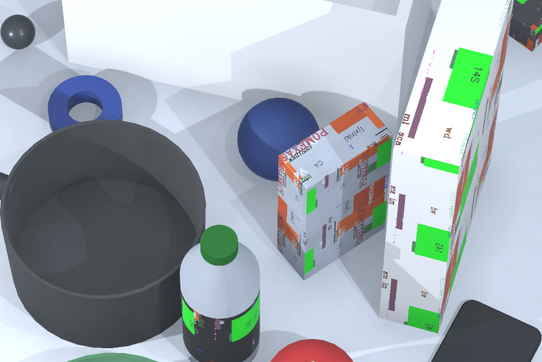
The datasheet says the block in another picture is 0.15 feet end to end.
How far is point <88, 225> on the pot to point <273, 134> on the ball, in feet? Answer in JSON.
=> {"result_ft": 0.6}
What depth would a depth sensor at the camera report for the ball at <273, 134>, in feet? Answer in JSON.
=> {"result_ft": 7.8}
